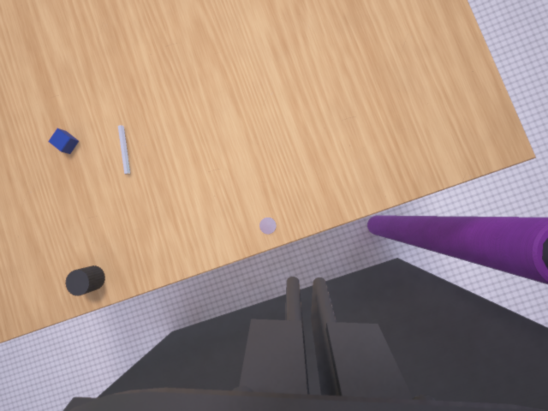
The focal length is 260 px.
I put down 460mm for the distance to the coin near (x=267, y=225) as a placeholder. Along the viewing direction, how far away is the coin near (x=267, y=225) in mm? 386mm
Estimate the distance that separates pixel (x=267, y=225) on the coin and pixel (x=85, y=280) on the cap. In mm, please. 277mm
